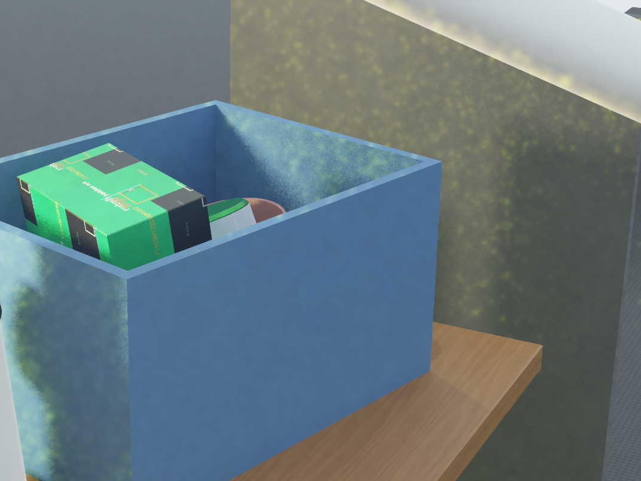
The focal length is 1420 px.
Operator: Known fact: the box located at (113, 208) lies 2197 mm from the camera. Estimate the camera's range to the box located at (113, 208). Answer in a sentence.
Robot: You said it's 2197 mm.
